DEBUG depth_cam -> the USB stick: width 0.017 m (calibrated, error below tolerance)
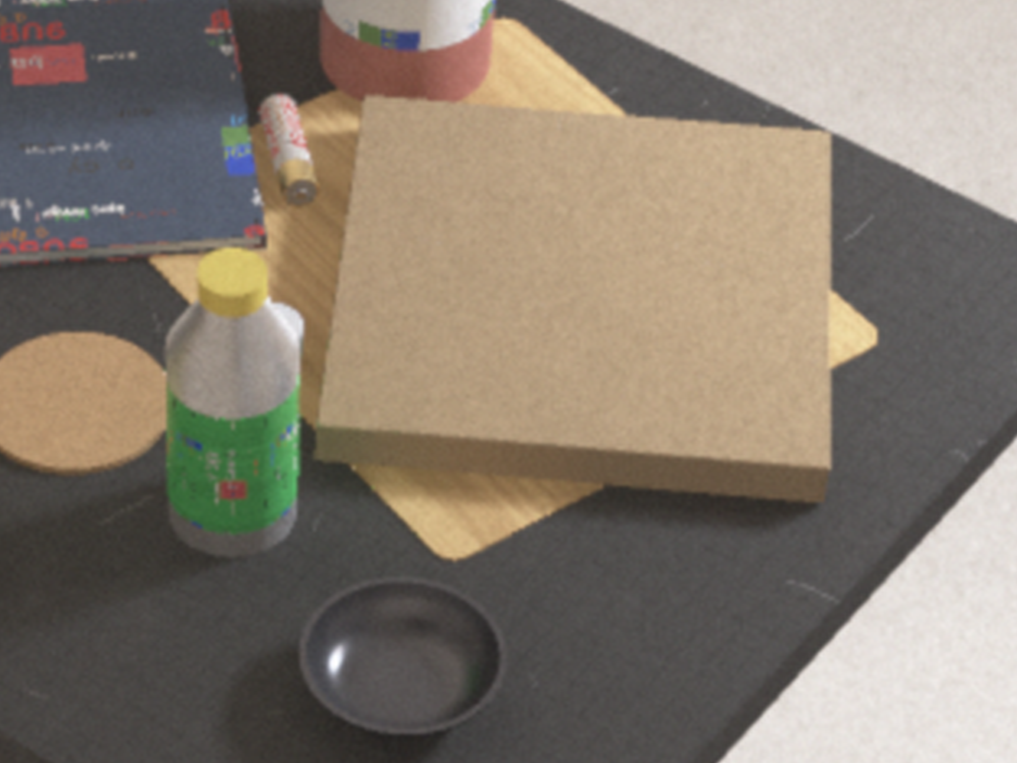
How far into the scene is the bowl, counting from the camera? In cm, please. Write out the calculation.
True span ≈ 8.8 cm
Edges: (301, 658), (506, 658)
Apparent span = 506 - 301 = 205 px
Focal length ≈ 3660 px
Depth = focal length * true span / apparent span = 3660 * 8.8 / 205 = 157.1 cm
